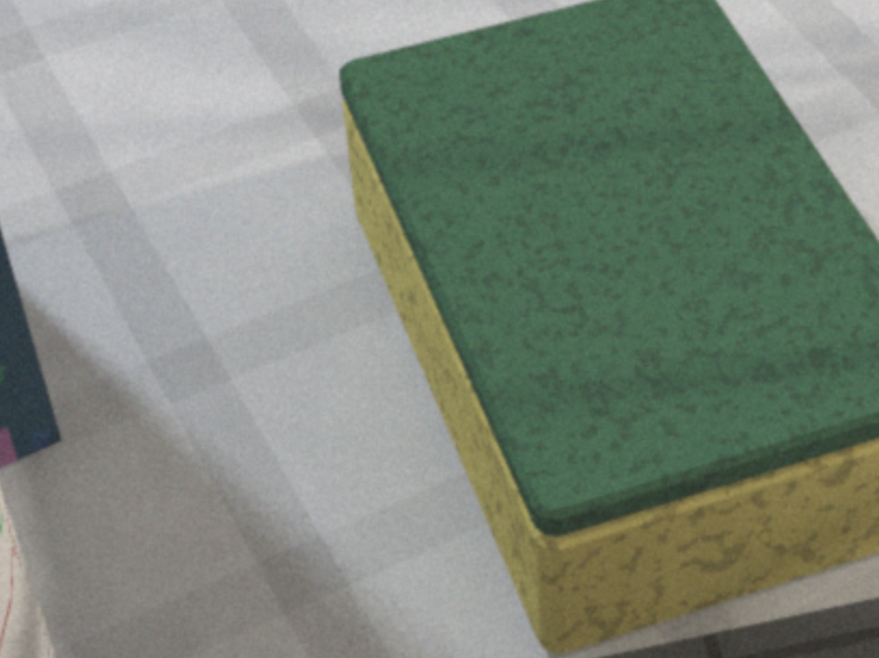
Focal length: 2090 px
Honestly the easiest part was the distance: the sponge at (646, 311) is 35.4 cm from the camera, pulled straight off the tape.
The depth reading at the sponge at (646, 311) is 35.4 cm.
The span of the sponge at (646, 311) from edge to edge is 8.3 cm.
